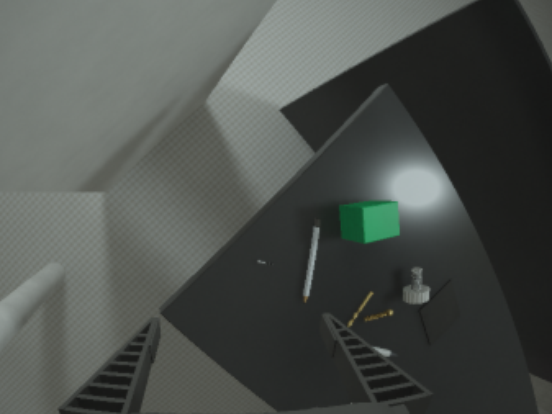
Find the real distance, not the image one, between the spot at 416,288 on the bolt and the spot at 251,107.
1.072 m
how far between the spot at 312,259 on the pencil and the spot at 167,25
0.363 m
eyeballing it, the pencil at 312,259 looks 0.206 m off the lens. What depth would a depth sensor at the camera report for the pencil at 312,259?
0.508 m
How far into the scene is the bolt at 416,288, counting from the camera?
0.562 m
